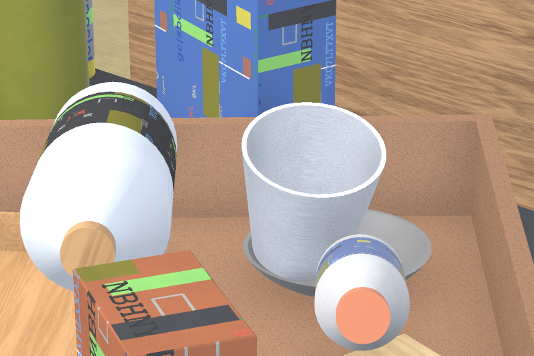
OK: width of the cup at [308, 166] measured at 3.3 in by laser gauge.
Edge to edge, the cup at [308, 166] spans 3.3 in.
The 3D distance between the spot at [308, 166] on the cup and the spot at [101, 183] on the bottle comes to 9.2 in.
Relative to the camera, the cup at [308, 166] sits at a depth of 52.6 in.
